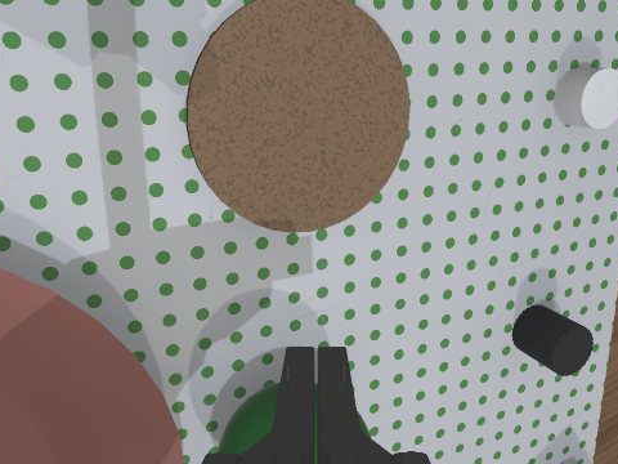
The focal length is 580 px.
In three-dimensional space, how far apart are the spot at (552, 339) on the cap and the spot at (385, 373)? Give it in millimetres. A straight line from the spot at (552, 339) on the cap to the spot at (385, 373) would be 88 mm long.
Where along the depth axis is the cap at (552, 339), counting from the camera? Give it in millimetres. In camera coordinates, the cap at (552, 339) has a depth of 295 mm.
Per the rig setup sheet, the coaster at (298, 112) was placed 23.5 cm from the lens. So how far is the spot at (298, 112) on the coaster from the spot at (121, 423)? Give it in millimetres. In the real scene, the spot at (298, 112) on the coaster and the spot at (121, 423) are separated by 142 mm, point to point.
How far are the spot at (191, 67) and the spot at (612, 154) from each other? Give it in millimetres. The Euclidean distance from the spot at (191, 67) to the spot at (612, 154) measures 231 mm.
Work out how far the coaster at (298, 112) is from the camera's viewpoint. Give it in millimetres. The coaster at (298, 112) is at a depth of 235 mm.
